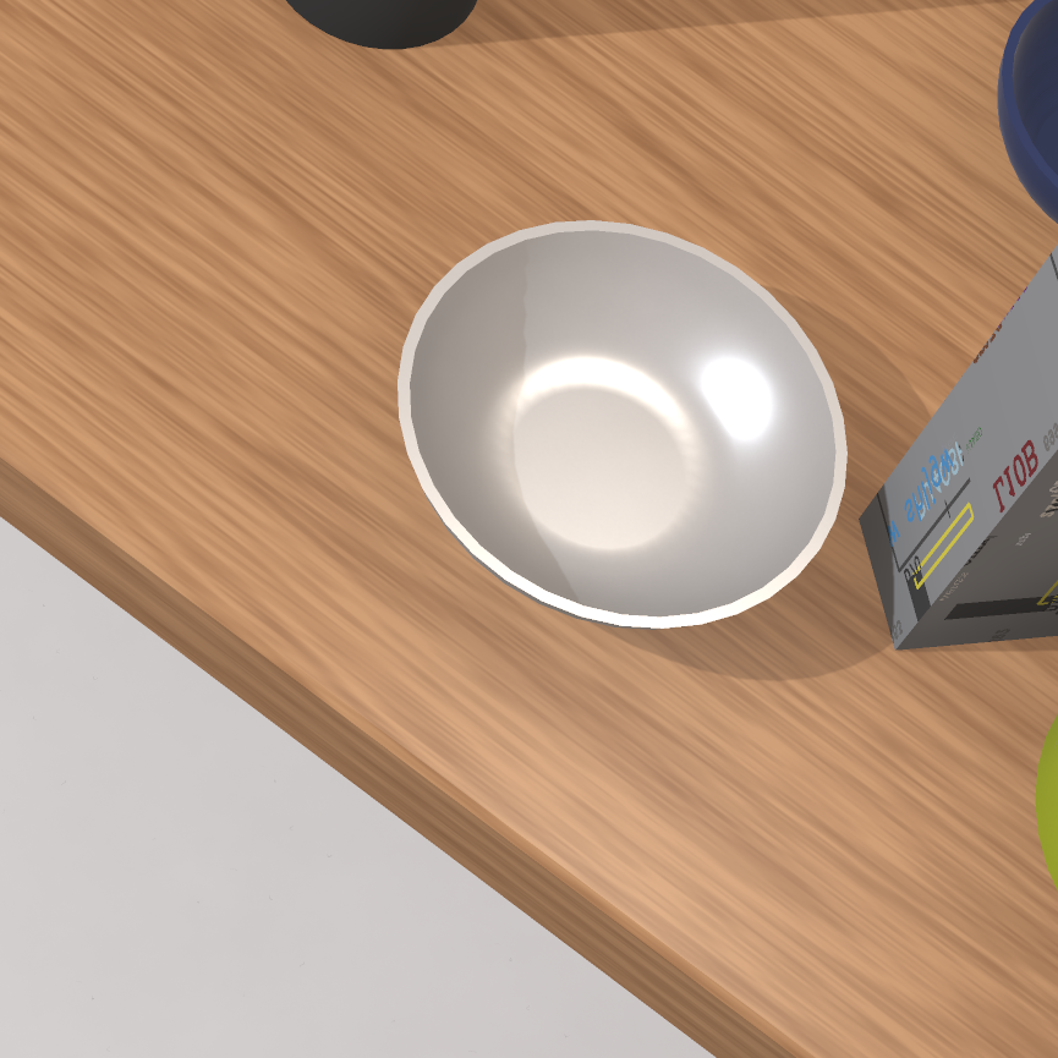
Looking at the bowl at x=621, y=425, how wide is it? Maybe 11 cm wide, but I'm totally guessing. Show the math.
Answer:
Depth ≈ 75.6 cm
Endpoints: (458, 262), (782, 586)
Apparent span = √((782 − 458)² + (586 − 262)²) = 458 px
Focal length ≈ 3130 px
Physical span = depth × apparent span ÷ focal length = 75.6 × 458 ÷ 3130 = 11.1 cm
